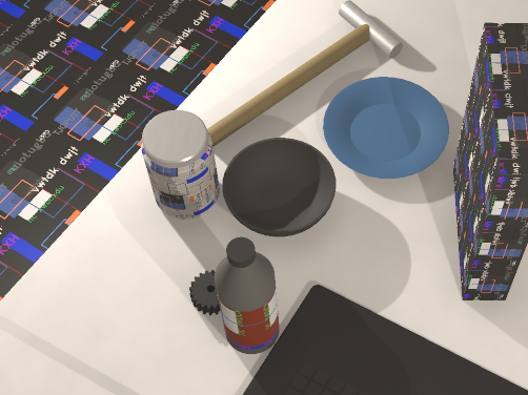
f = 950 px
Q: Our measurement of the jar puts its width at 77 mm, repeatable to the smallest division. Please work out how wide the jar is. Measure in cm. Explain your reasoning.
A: Real span ≈ 7.7 cm (given)
No estimate is needed, so the answer is 7.7 cm.
